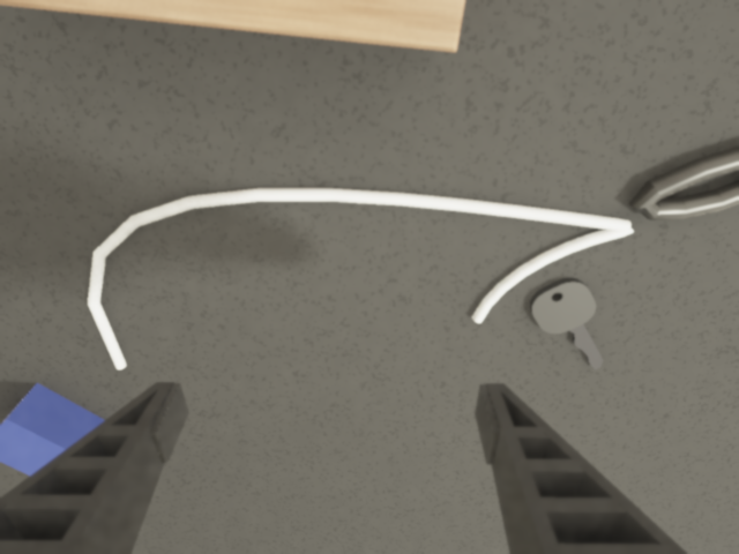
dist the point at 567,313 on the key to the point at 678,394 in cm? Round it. 7 cm
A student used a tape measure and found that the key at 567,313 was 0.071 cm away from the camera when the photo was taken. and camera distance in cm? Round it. 0.071 cm can't be right. It looks like about 17 cm.
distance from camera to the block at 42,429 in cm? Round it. 19 cm
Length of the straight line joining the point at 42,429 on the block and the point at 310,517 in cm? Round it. 13 cm
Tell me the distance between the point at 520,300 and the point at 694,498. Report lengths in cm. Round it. 16 cm
